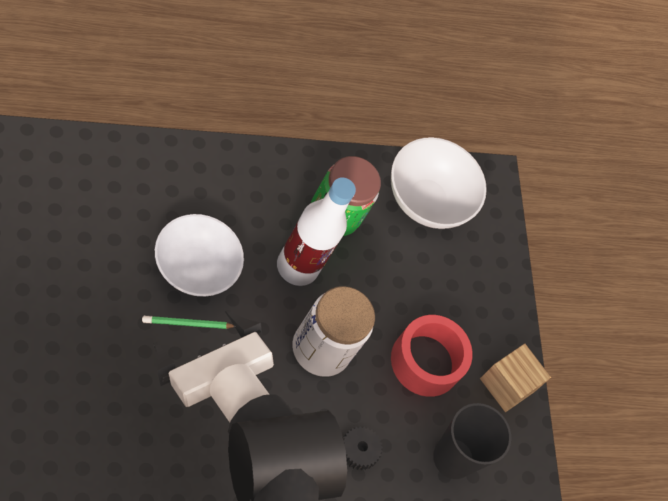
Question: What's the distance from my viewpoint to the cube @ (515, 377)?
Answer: 1.98 metres.

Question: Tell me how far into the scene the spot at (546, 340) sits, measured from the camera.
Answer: 2.82 metres.

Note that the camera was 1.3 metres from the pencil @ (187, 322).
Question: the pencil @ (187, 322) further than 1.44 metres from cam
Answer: No.

